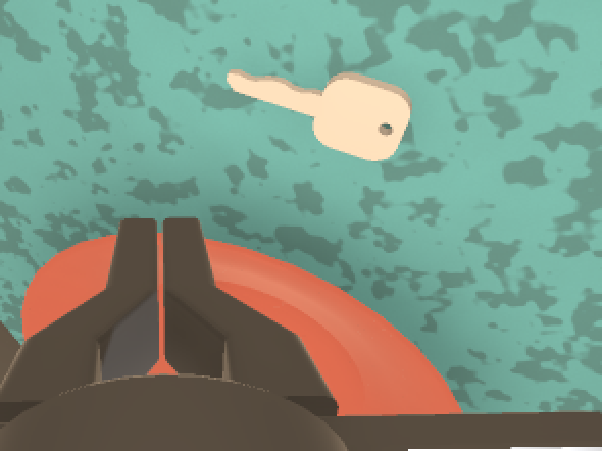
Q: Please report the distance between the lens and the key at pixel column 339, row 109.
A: 8.4 inches
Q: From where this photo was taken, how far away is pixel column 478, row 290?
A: 9.9 inches
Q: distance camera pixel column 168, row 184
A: 10 inches
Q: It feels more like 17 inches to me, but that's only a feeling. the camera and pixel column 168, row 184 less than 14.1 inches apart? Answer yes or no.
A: yes
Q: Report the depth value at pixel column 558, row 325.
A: 10 inches
